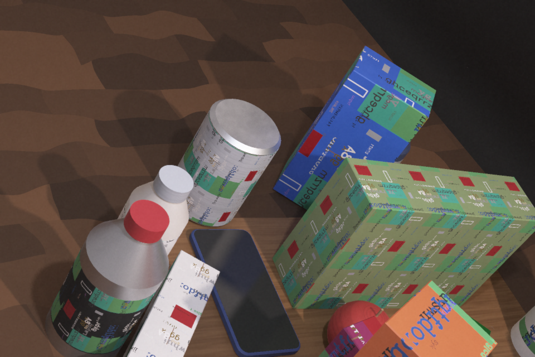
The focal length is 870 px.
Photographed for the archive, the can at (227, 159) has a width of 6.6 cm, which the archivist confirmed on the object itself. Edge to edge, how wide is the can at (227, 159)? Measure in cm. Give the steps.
Physical size = 6.6 cm (given)
Answer: 6.6 cm
